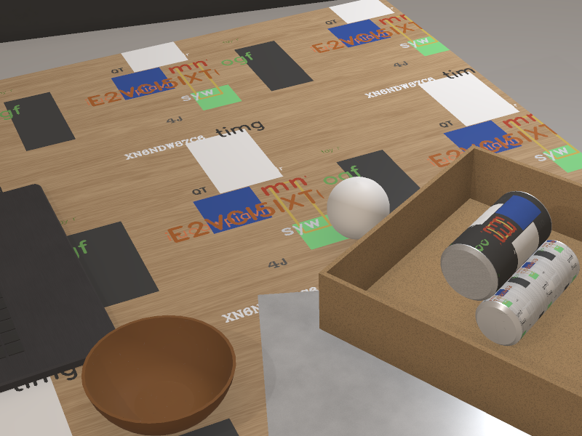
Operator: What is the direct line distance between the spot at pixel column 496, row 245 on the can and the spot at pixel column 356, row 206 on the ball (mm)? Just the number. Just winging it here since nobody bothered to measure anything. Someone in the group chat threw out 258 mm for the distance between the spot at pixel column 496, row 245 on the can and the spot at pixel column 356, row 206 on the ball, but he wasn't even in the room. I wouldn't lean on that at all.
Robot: 193
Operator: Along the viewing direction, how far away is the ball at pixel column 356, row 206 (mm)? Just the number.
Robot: 1187
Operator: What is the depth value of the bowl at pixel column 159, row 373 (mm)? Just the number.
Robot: 1056
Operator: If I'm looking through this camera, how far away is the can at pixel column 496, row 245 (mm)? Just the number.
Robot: 1050
